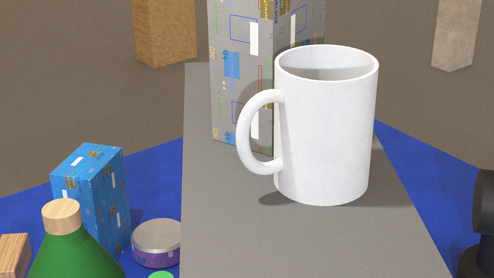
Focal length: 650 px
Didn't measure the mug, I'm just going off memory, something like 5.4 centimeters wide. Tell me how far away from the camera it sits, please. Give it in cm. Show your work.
Actual size ≈ 10.2 cm
Edge pixels: (239, 117), (373, 129)
Size in pixels = √((373 - 239)² + (129 - 117)²) = 135 px
Depth = focal length · actual size / size in pixels = 650 · 10.2 / 135 = 49.1 cm
